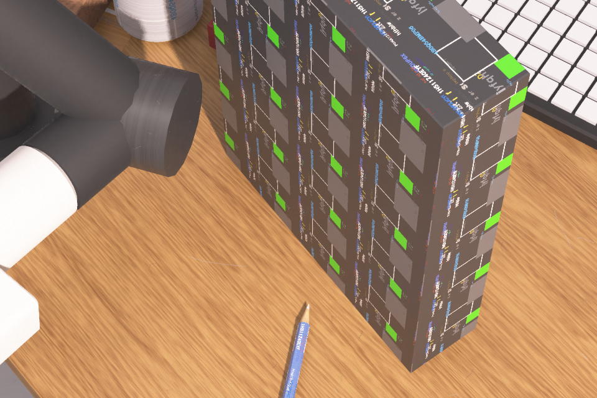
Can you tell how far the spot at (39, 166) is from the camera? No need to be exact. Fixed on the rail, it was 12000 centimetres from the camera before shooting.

12000 centimetres can't be right. It looks like about 84 centimetres.

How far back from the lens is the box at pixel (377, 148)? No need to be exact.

76 centimetres

